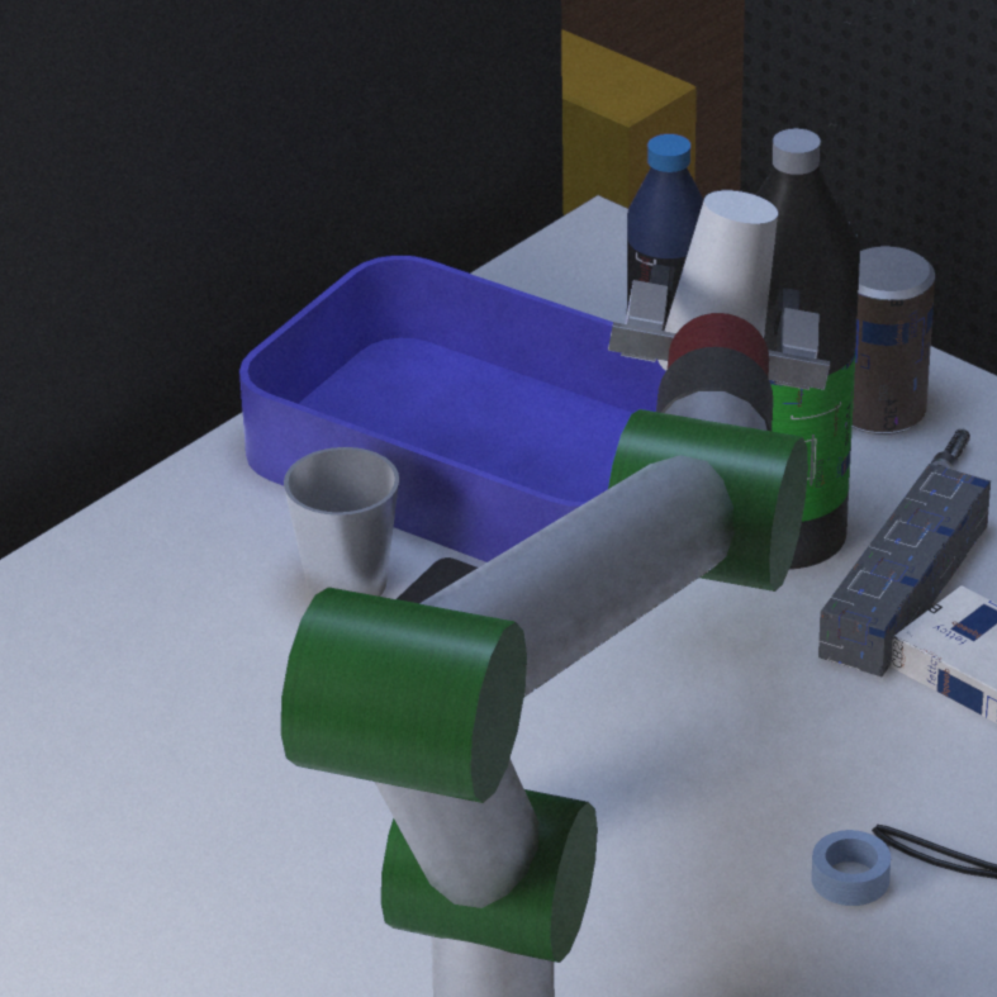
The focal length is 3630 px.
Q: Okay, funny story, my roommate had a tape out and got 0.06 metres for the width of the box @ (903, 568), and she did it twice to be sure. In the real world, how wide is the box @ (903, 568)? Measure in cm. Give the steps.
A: Actual size = 6.0 cm (given)
No estimate is needed, so the answer is 6.0 cm.
